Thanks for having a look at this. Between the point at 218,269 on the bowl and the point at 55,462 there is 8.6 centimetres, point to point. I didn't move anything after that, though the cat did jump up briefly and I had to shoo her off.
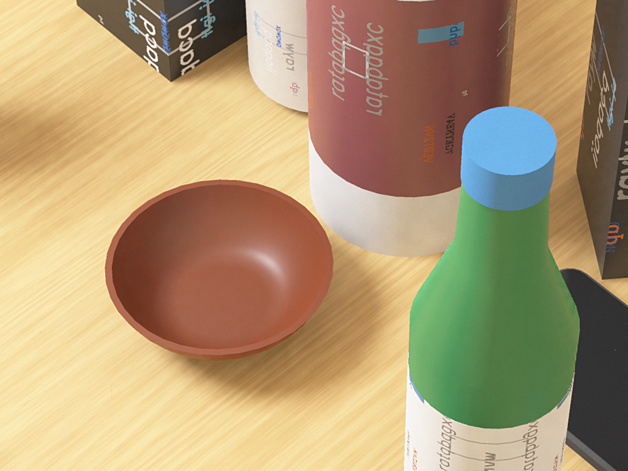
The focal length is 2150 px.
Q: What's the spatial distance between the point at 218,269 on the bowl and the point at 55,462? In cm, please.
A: 8.6 centimetres
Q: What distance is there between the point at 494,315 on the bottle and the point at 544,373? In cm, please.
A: About 2.3 centimetres
